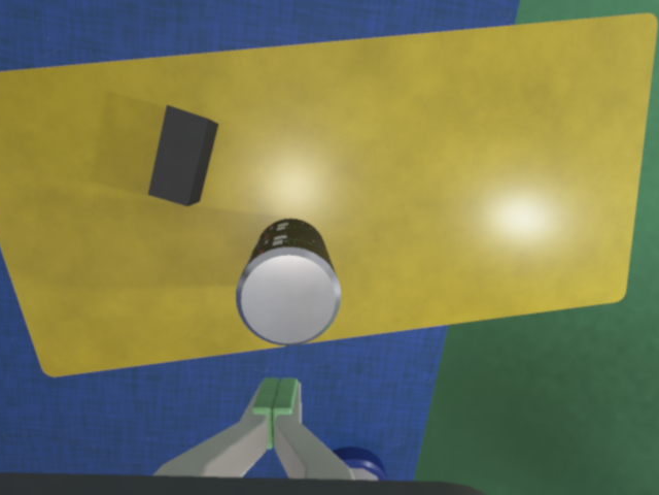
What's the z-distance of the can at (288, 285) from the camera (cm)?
about 20.9 cm
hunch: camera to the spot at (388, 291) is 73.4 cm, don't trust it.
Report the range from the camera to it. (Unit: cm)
about 34.9 cm
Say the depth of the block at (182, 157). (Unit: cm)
about 26.5 cm
